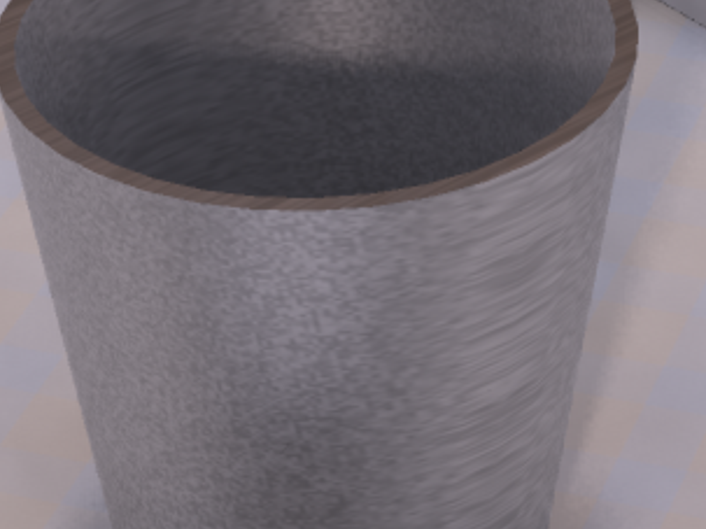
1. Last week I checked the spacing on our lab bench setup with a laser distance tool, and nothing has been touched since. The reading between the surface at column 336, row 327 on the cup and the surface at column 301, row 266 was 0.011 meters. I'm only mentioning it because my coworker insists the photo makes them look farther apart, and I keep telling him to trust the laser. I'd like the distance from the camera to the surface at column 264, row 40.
approximately 0.575 meters
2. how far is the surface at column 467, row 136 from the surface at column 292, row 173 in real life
approximately 0.027 meters
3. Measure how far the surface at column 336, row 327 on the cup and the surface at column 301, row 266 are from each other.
0.011 meters
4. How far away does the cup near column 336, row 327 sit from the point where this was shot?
approximately 0.513 meters
